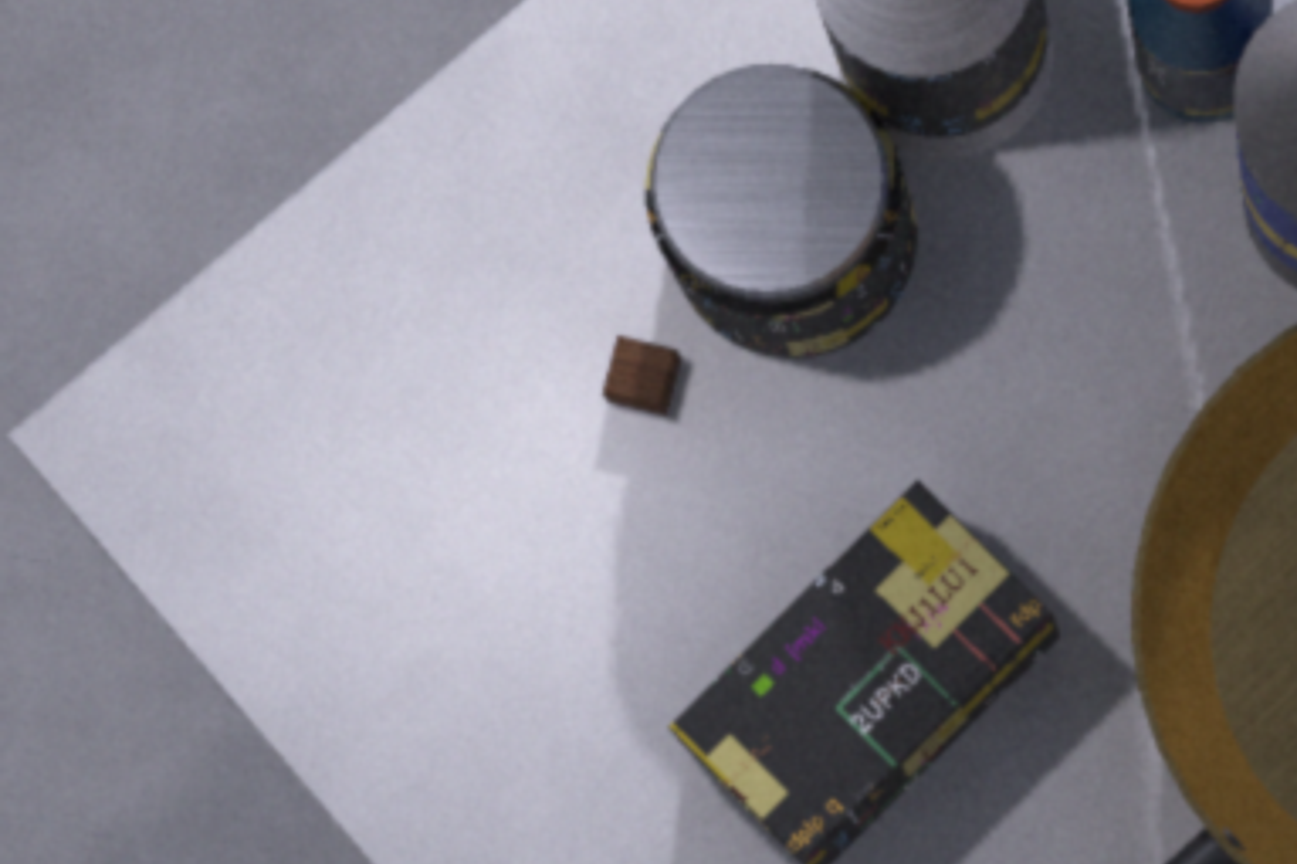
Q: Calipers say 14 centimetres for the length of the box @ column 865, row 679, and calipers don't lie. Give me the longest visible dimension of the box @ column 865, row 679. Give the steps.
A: True span ≈ 14.0 cm (your figure)
No estimate is needed, so the answer is 14.0 cm.
